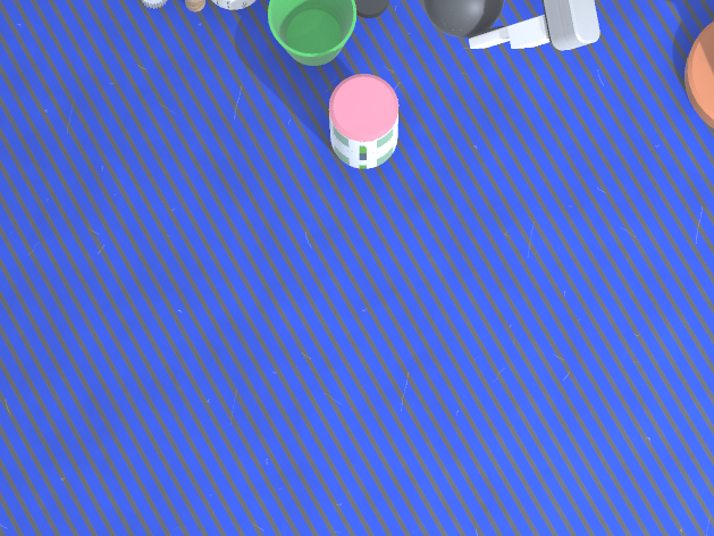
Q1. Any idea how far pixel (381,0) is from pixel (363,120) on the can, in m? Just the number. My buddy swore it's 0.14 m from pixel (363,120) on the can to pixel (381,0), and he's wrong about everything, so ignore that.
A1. 0.19

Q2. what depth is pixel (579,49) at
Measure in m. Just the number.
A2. 2.72

